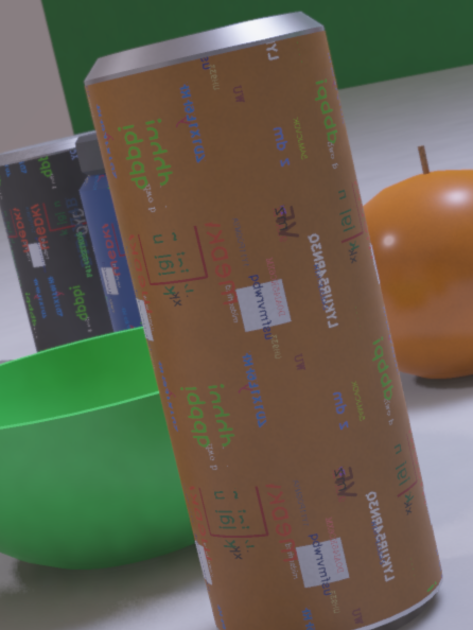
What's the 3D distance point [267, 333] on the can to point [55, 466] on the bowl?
3.9 in.
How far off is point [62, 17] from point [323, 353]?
206.3 in.
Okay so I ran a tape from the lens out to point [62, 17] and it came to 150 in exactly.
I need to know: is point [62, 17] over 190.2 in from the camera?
No.
